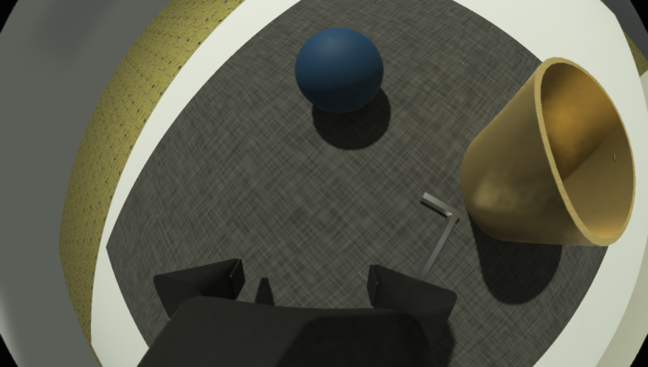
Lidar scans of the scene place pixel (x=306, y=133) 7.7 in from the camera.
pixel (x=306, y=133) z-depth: 7.7 in
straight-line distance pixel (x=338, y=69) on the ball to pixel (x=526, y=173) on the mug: 4.8 in
